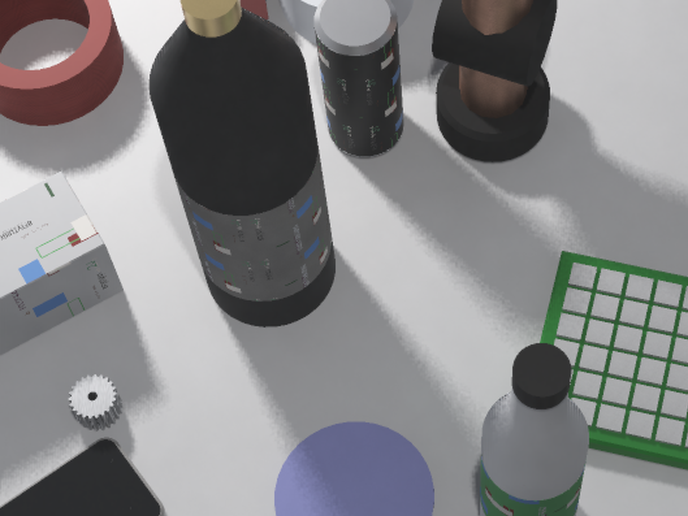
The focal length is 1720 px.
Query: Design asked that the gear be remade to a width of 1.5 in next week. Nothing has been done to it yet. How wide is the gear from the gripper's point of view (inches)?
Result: 1.2 in.
